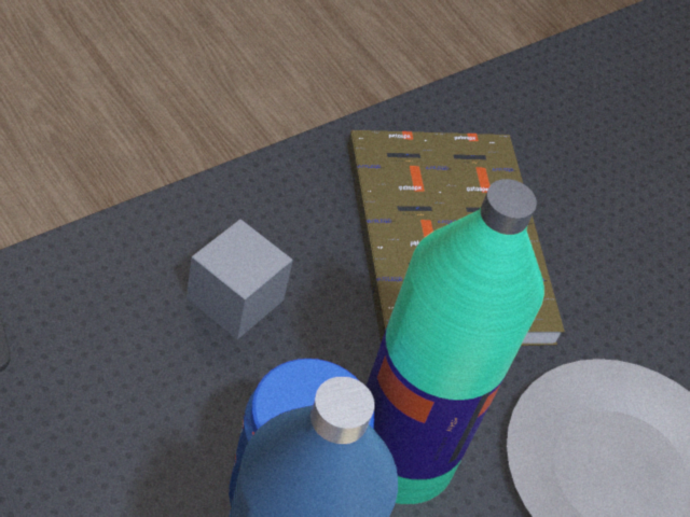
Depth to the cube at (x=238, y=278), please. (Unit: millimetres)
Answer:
963 millimeters
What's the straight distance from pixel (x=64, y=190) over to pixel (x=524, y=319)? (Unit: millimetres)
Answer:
1399 millimeters
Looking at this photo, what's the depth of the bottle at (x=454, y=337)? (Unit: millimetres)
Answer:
759 millimeters
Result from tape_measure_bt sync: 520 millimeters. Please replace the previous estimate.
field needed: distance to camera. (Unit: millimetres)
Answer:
520 millimeters
